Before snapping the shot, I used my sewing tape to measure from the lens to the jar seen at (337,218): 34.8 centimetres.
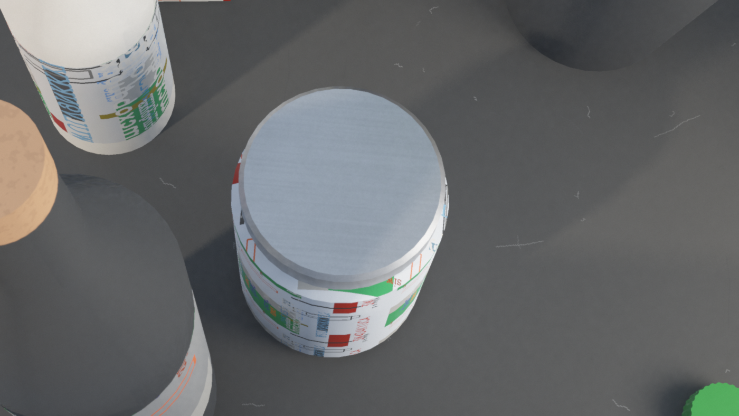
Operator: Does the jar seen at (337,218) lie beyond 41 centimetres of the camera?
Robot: No.
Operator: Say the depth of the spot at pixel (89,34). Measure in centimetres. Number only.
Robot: 36.6
